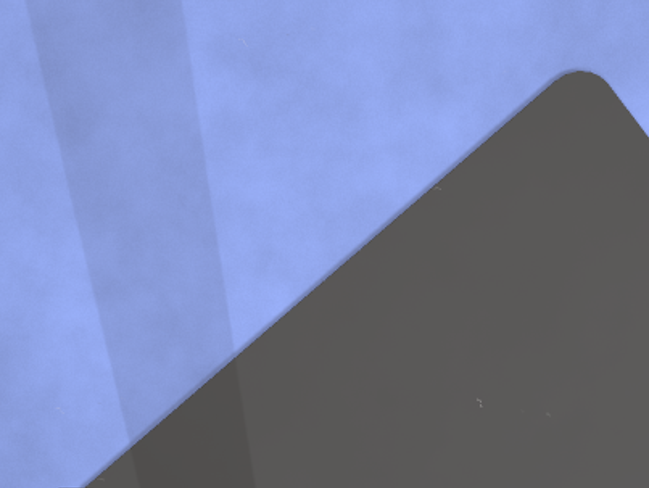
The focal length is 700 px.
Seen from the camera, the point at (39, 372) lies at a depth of 32.7cm.
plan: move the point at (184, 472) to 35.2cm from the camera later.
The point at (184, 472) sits 33.4cm from the camera.
